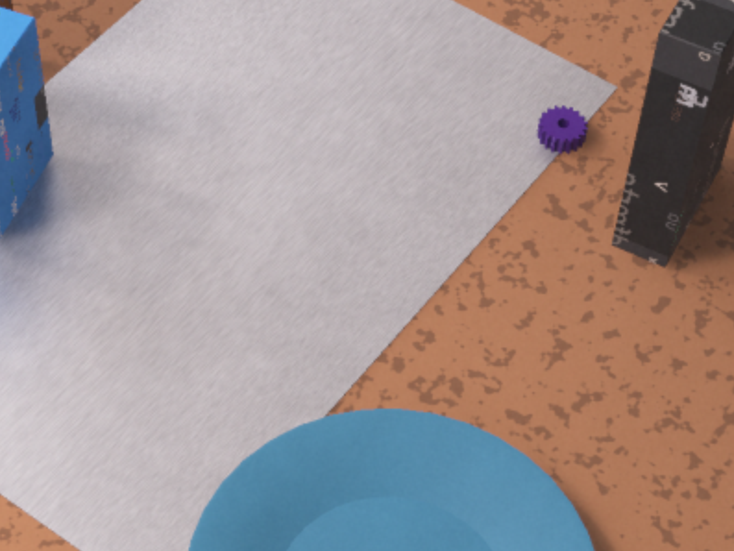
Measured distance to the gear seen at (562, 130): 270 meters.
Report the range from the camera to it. That 270 meters doesn't fit this picture. I'd estimate 1.206 meters.
